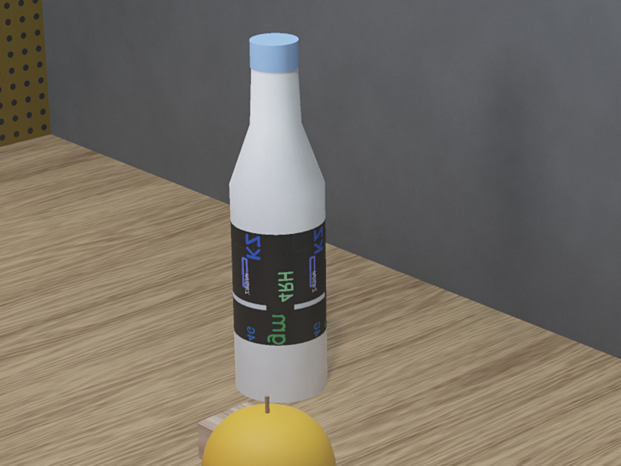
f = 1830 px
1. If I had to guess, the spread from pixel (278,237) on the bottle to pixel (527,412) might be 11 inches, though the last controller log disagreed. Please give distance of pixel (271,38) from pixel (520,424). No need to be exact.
11 inches
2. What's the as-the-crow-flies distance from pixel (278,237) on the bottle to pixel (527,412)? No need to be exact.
8 inches
